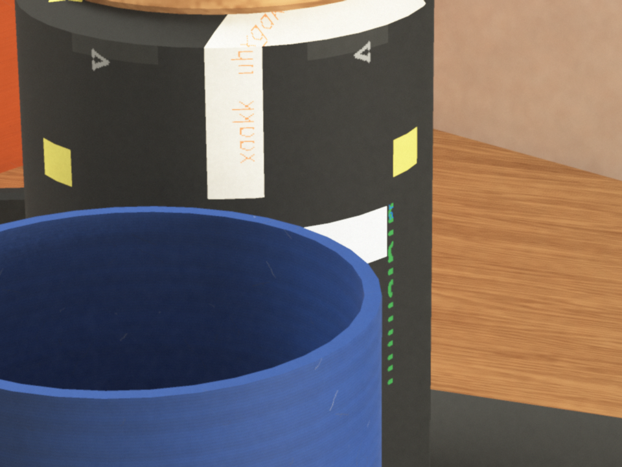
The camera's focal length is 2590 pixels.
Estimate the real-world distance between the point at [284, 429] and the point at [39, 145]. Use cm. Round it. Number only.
14
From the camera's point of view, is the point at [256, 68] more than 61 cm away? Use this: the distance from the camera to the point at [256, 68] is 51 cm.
no
